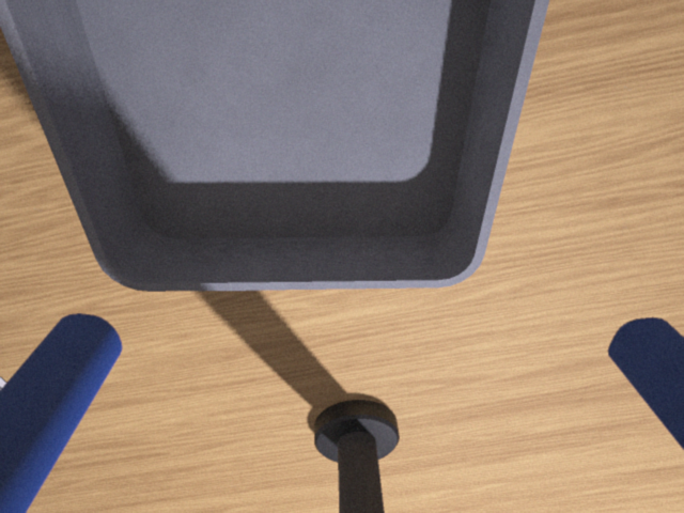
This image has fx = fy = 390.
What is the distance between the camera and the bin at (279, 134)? 0.247 metres.
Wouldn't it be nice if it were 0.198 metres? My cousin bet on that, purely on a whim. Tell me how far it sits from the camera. 0.247 metres.
